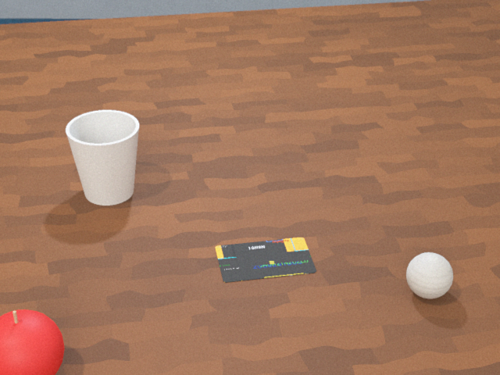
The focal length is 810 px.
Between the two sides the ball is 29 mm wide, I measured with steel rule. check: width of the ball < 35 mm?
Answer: yes
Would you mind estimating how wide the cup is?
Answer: 45 mm
